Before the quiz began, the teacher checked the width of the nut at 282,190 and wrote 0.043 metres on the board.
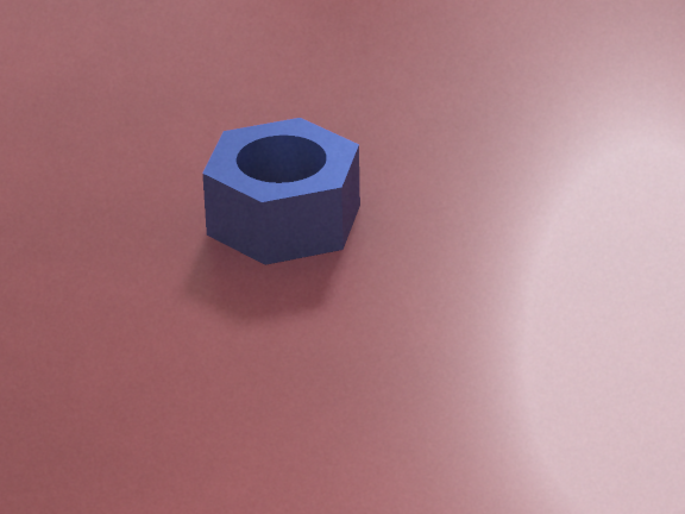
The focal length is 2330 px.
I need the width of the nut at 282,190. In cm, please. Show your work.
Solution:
Actual span ≈ 4.3 cm (your figure)
So the width is 4.3 cm.
